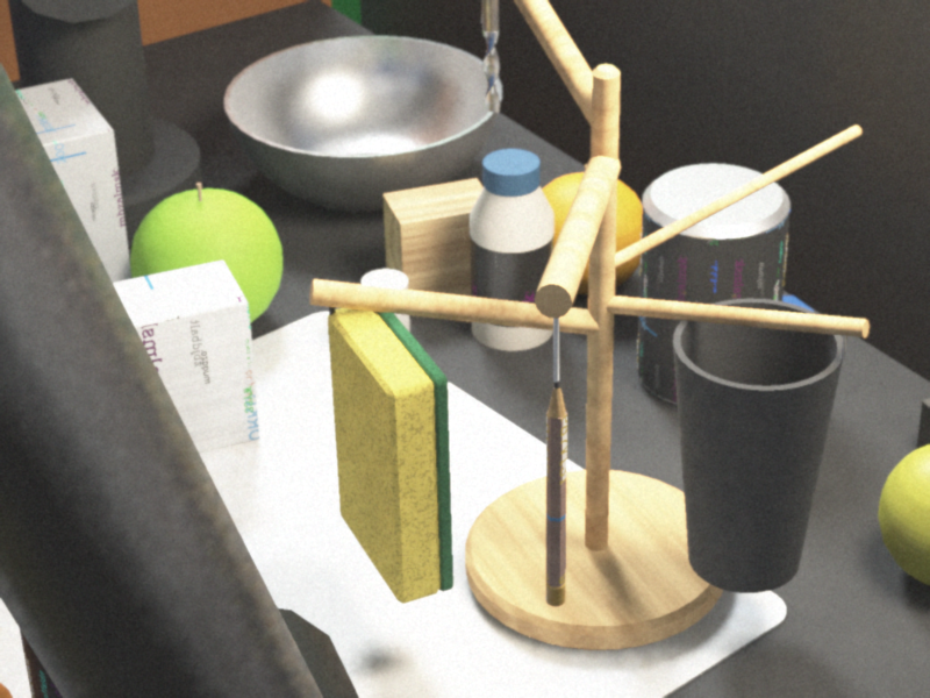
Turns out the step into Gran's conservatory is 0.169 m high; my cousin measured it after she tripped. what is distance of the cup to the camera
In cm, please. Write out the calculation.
Real size ~ 5.7 cm
Endpoints: (682, 453), (819, 467)
Size in pixels = sqrt((819 - 682)**2 + (467 - 453)**2) = 138 px
Focal length ~ 2020 px
Depth = focal length * real size / size in pixels = 2020 * 5.7 / 138 = 83.4 cm
